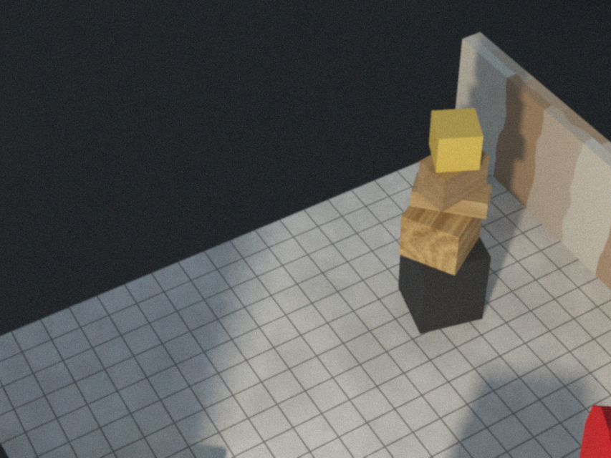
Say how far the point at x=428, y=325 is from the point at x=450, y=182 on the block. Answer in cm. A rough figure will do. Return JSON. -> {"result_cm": 15}
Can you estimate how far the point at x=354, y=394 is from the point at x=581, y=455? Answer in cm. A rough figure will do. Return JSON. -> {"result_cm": 33}
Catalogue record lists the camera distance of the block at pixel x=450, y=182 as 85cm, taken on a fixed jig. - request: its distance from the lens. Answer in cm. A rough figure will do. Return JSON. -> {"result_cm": 85}
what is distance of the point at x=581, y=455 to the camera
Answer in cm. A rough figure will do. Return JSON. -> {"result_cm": 60}
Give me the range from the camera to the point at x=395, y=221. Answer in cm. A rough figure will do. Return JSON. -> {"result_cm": 105}
